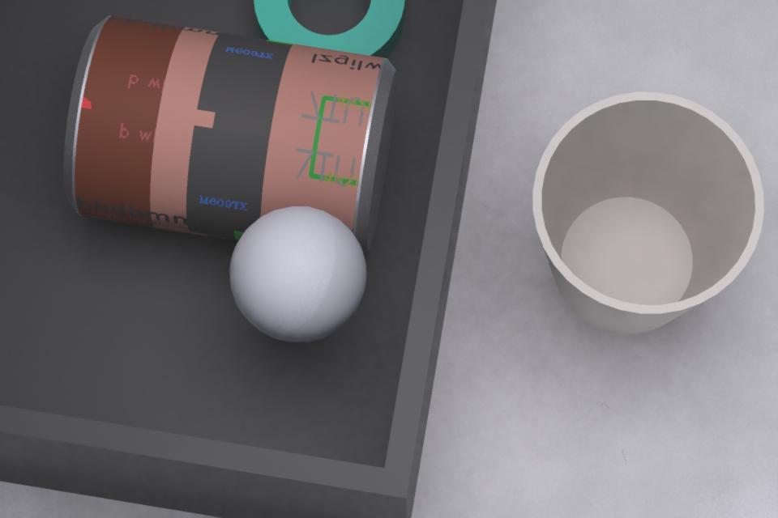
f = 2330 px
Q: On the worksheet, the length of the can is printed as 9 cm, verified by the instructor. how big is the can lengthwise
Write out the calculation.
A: Actual size ≈ 9.0 cm (your figure)
Answer: 9.0 cm
